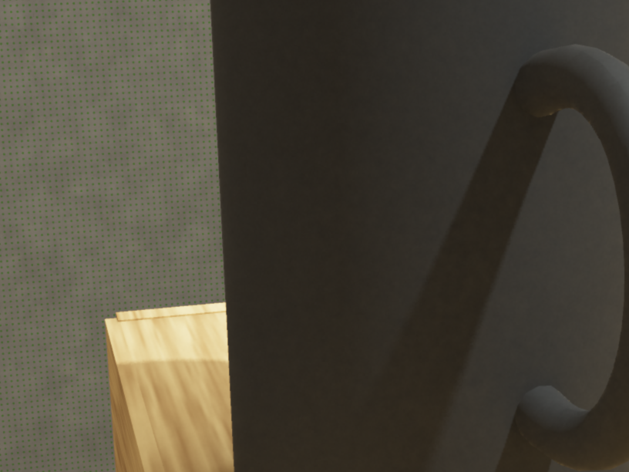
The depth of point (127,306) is 278.5 cm.
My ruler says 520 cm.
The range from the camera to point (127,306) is 520 cm.
